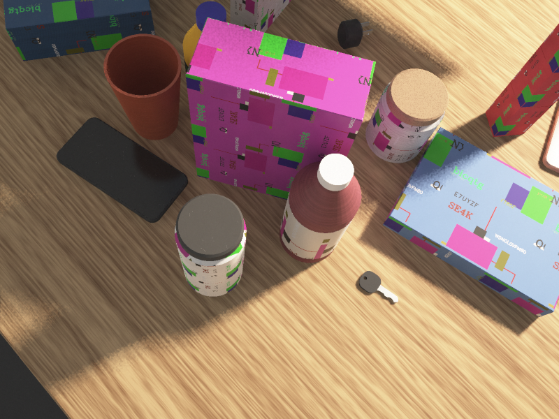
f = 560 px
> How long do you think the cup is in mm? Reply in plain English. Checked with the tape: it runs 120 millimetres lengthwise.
The longest visible dimension of the cup is 120 millimetres.
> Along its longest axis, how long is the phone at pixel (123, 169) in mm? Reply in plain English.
The true length of the phone at pixel (123, 169), not its pixel size, is 146 millimetres.
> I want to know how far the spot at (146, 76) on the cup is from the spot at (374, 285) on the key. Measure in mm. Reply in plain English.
Measured in 3D, the distance from the spot at (146, 76) on the cup to the spot at (374, 285) on the key is 356 millimetres.
